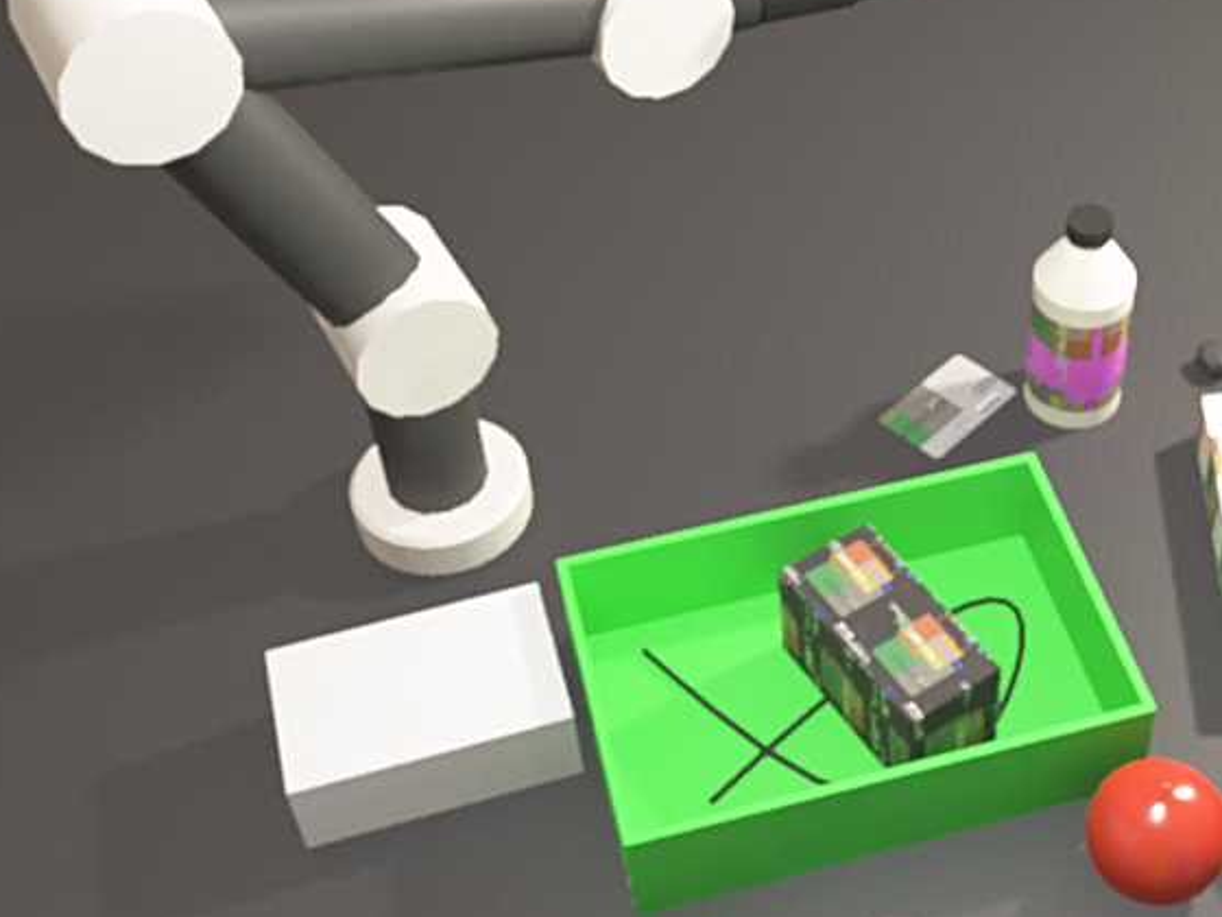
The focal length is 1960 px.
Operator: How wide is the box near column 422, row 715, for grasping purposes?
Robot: 113 mm
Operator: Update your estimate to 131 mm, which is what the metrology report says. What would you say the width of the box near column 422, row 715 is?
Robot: 131 mm
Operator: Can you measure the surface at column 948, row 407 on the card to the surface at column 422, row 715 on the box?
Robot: 496 mm
